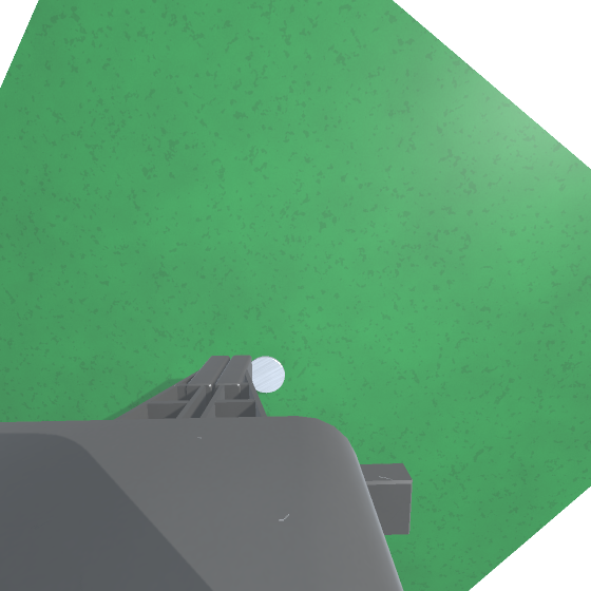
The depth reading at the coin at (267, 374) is 159 millimetres.
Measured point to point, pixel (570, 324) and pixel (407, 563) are 193 millimetres apart.
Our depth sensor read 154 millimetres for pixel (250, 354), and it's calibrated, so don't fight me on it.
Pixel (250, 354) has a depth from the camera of 154 millimetres.
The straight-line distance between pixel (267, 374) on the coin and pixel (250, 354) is 16 millimetres.
